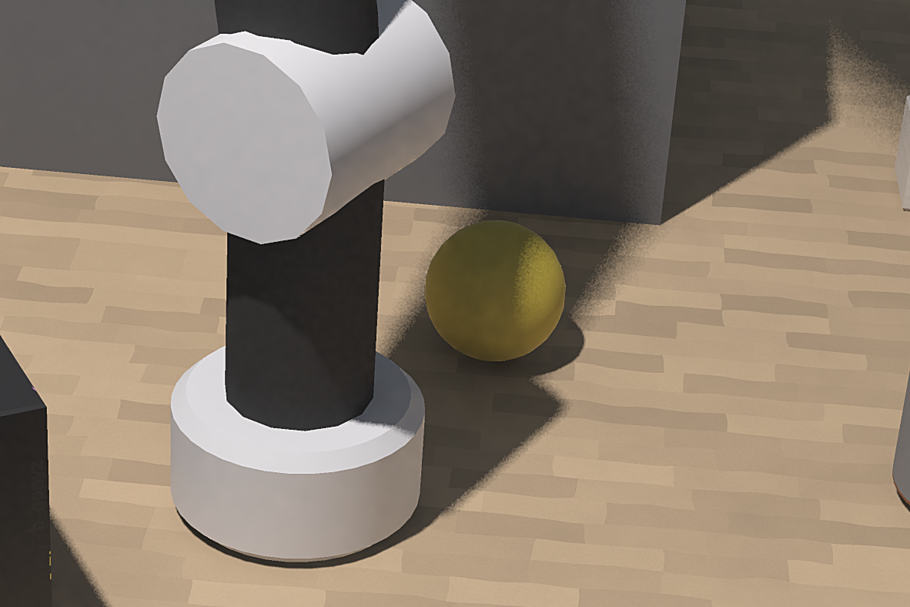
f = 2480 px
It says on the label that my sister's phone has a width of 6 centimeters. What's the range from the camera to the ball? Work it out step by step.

Real size ≈ 4.2 cm
Edges: (425, 290), (564, 290)
Size in pixels = 564 - 425 = 139 px
Depth = focal length * real size / size in pixels = 2480 * 4.2 / 139 = 74.9 cm
